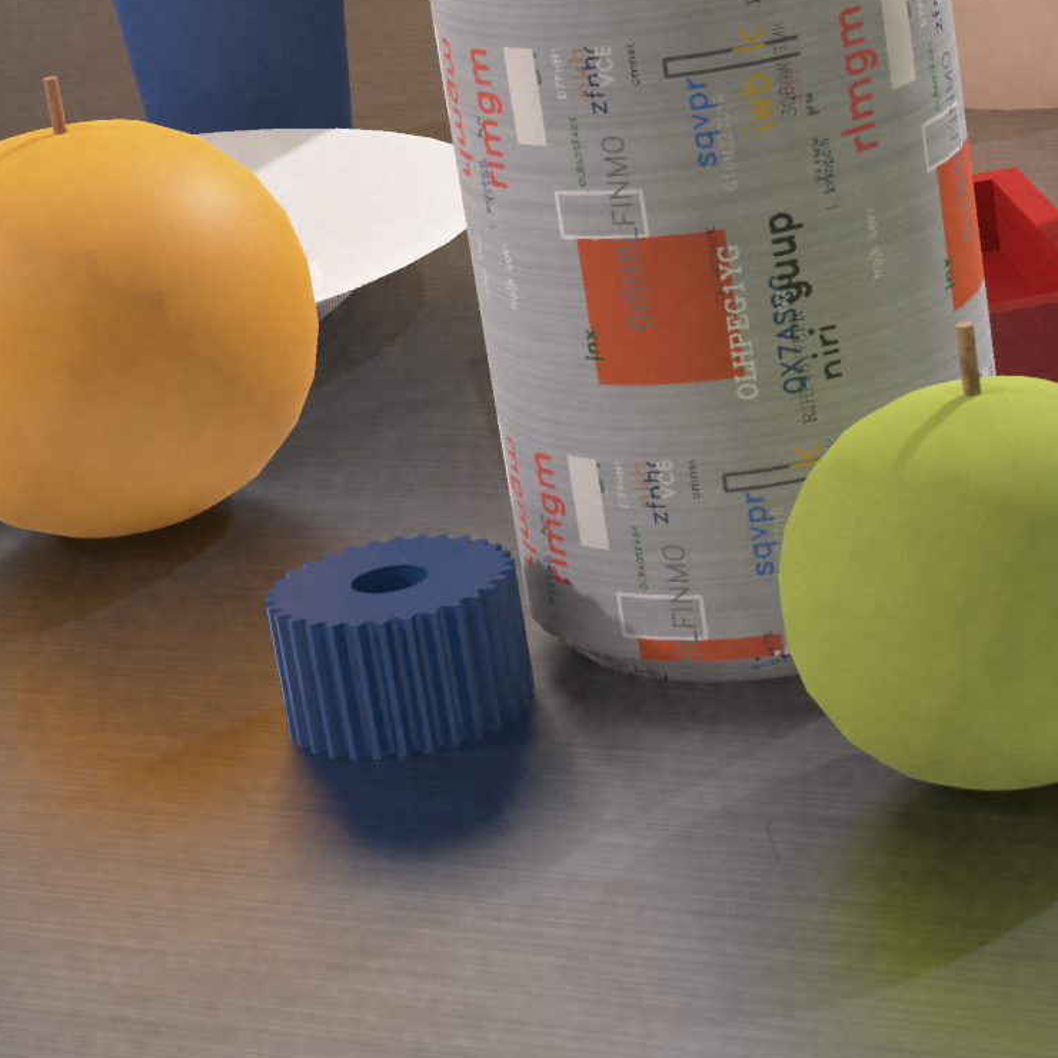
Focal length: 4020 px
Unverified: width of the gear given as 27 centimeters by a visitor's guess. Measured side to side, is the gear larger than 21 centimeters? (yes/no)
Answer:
No
